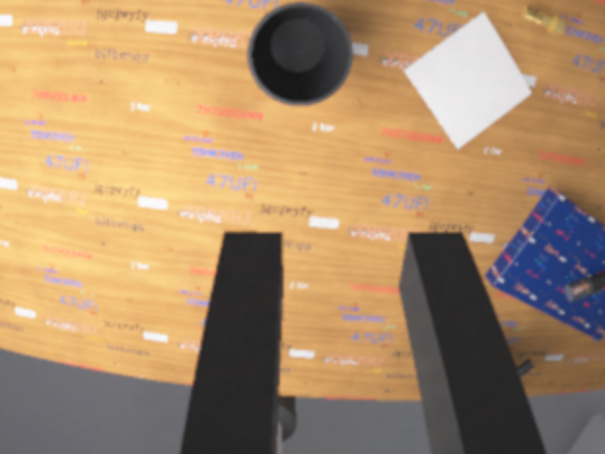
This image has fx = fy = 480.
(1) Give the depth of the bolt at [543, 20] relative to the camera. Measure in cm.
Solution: 36.9
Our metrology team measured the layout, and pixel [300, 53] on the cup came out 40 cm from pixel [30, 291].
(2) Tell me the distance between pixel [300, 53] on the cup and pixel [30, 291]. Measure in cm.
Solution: 40
